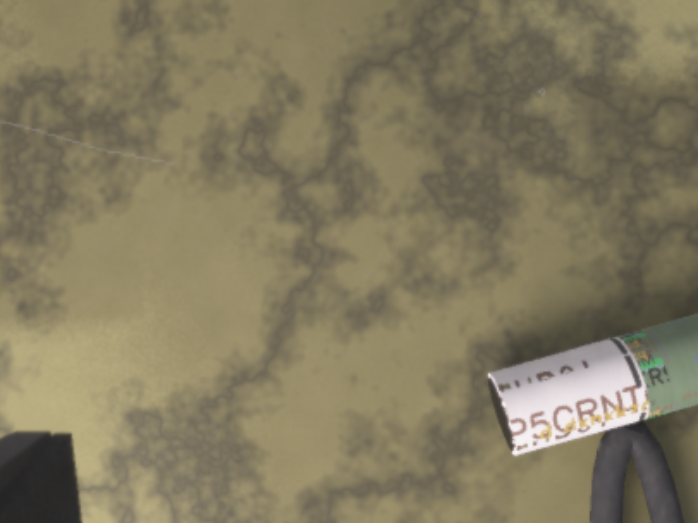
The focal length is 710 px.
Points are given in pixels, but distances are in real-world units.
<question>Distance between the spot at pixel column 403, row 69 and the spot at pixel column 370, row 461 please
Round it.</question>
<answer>9 cm</answer>
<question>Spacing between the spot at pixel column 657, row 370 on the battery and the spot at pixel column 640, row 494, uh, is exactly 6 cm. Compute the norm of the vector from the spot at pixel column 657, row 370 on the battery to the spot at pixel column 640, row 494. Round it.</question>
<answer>6 cm</answer>
